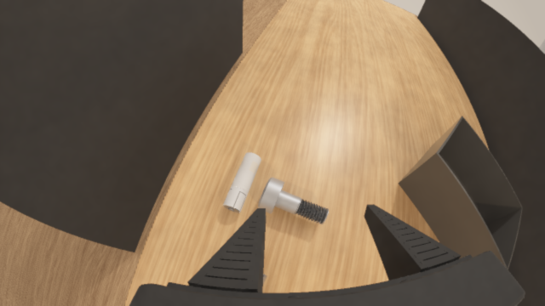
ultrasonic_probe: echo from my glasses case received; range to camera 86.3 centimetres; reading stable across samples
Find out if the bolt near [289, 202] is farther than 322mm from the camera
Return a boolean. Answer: false
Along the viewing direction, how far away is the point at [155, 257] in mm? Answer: 194mm
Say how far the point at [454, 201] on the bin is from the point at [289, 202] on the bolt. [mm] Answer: 208mm
